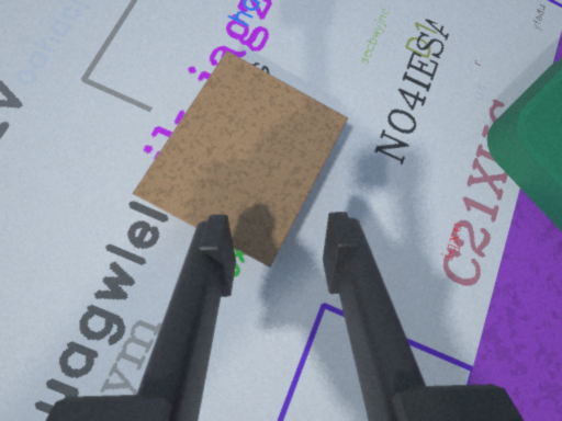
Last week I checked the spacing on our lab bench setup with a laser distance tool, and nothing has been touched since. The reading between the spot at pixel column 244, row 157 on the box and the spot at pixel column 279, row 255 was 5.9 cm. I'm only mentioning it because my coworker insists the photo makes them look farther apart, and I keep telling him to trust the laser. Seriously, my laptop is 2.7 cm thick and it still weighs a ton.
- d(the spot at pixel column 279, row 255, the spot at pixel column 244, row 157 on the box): 5.9 cm
